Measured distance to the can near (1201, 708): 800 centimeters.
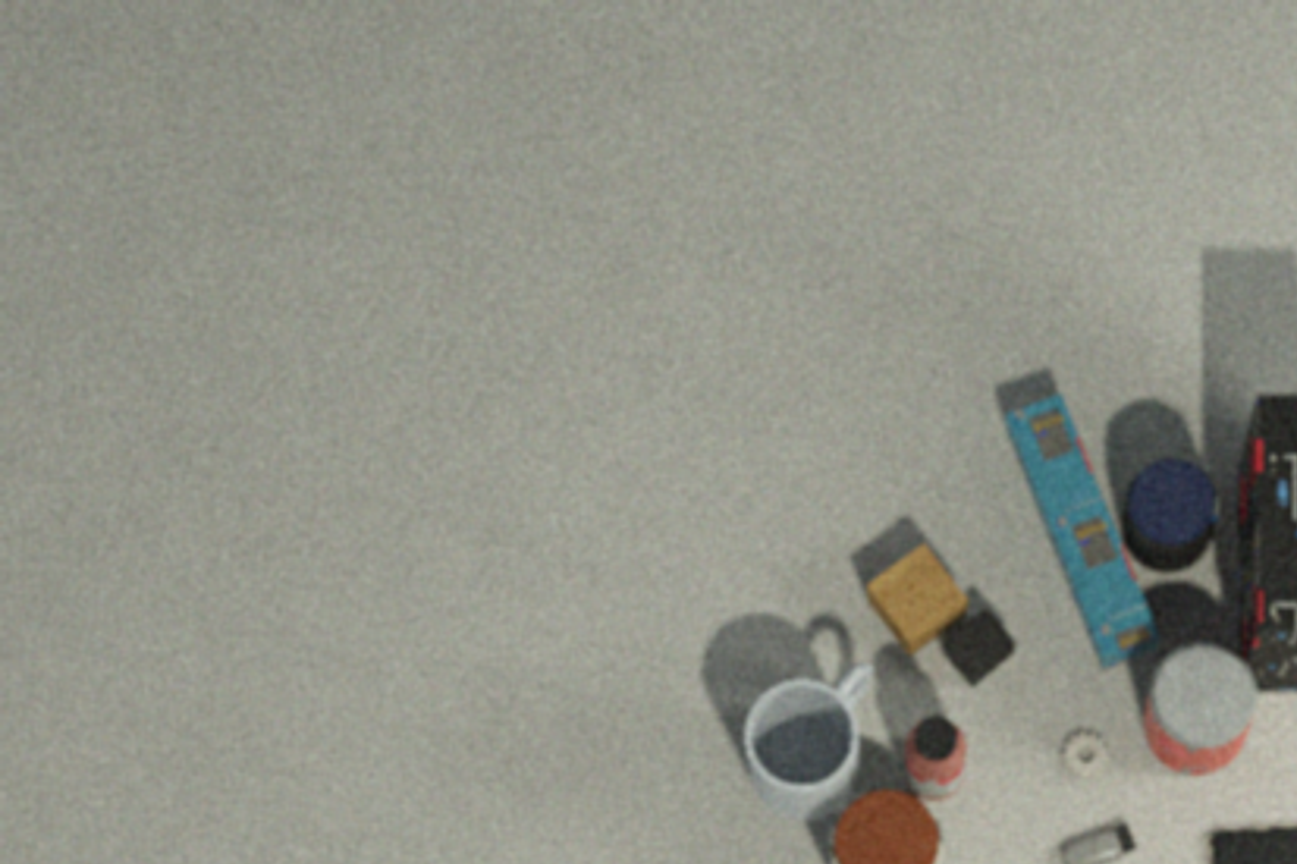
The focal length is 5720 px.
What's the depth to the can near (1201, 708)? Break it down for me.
Depth = 800.0 cm (your figure)
So the depth is 800.0 cm.
